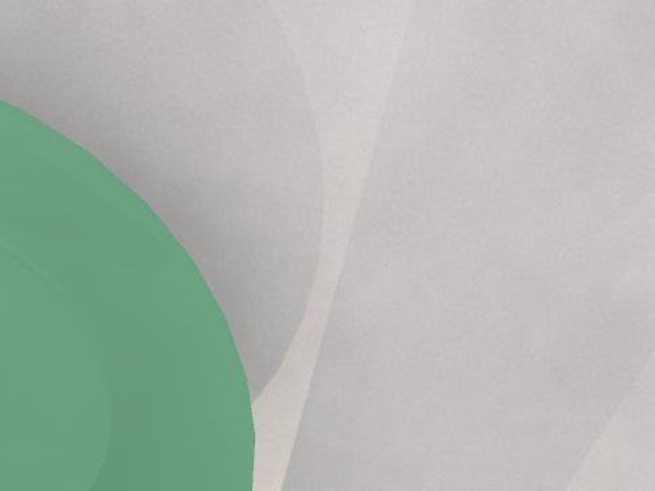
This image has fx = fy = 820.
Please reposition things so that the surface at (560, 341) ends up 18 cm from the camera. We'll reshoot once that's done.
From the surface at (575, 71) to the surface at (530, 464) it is 10.2 cm.
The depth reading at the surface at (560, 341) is 20.2 cm.
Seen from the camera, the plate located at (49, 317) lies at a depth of 19.7 cm.
